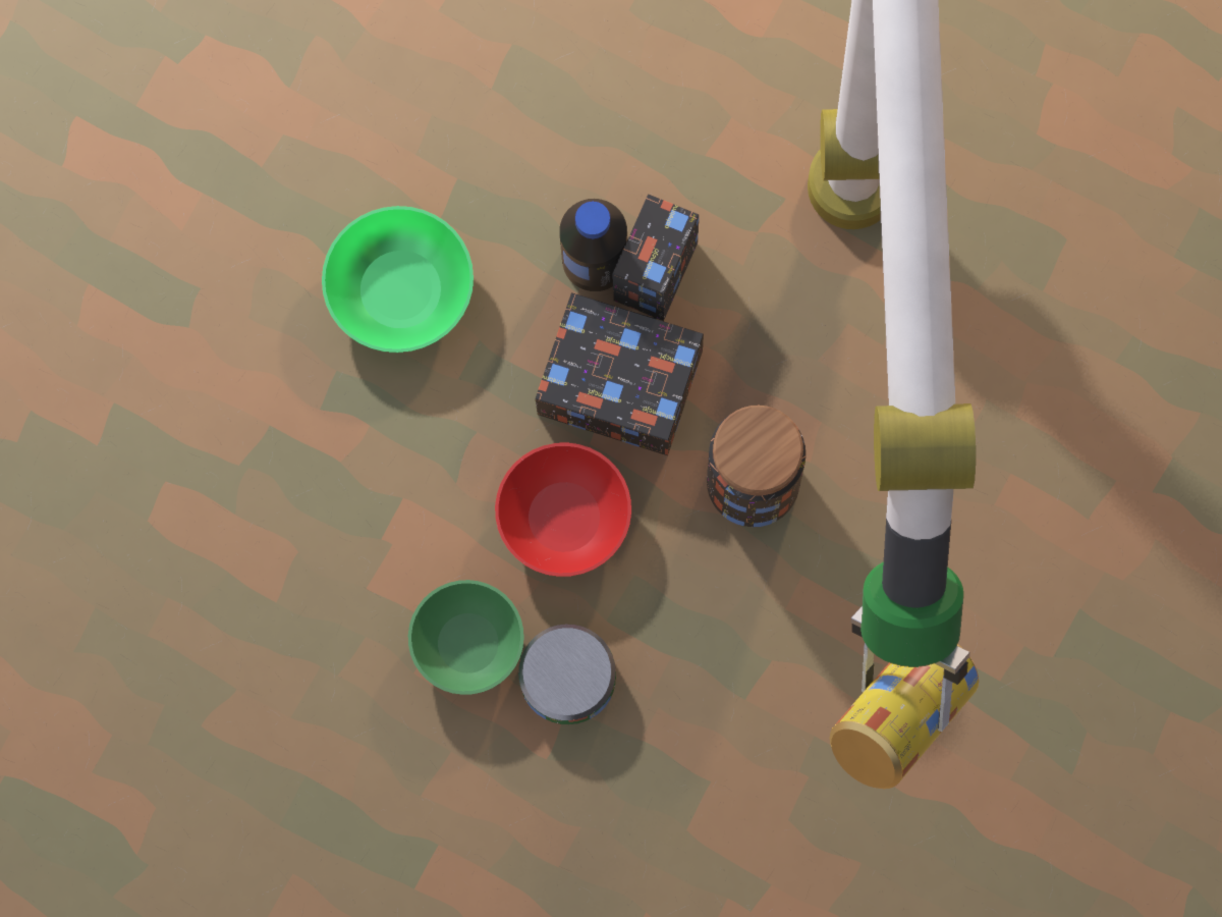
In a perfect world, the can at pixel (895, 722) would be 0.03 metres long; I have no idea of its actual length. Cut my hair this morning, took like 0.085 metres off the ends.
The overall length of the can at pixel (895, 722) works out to 0.11 metres.
